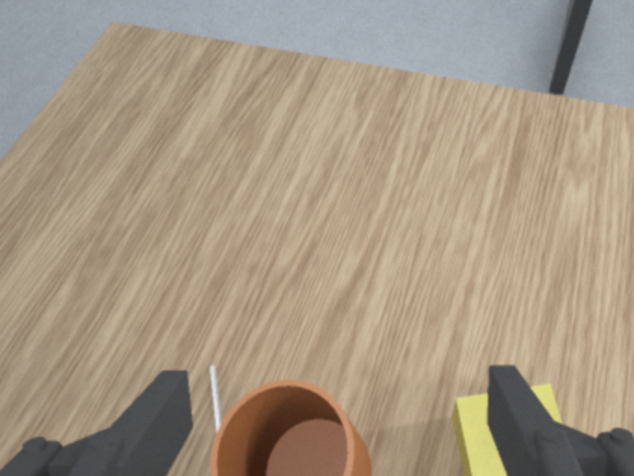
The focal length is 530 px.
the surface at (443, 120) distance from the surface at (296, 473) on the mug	296 millimeters
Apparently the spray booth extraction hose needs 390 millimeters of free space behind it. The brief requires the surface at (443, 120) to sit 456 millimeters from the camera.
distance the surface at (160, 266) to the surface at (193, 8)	1606 millimeters
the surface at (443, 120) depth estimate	440 millimeters
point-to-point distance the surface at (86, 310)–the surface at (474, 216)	299 millimeters
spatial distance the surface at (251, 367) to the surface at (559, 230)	241 millimeters
